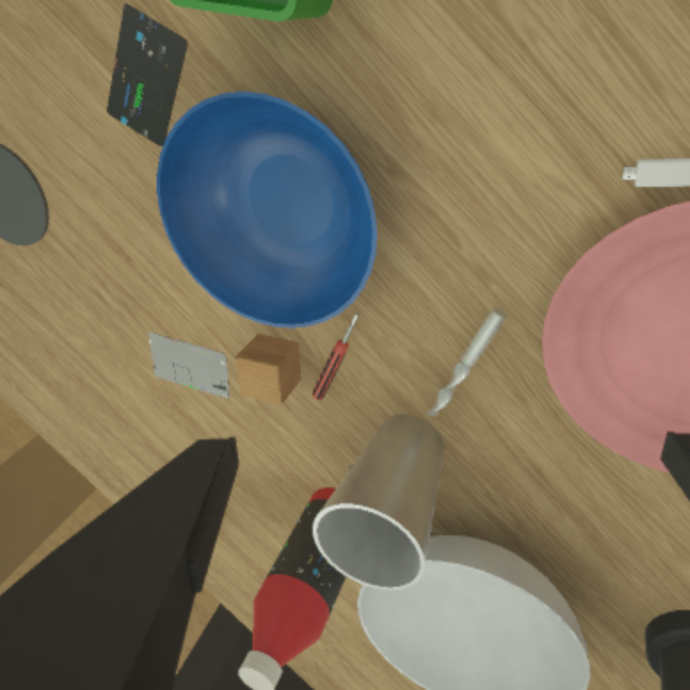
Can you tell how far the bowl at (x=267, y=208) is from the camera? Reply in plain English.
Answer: 41.9 centimetres.
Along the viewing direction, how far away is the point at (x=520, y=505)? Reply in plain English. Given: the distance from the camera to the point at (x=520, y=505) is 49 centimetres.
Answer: It's 49 centimetres, as stated.
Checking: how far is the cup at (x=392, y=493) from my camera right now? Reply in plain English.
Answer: 40.1 centimetres from the camera.
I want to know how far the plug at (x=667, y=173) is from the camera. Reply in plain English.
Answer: Depth: 30.4 centimetres.
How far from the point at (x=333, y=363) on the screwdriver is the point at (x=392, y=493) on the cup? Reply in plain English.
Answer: 12 centimetres
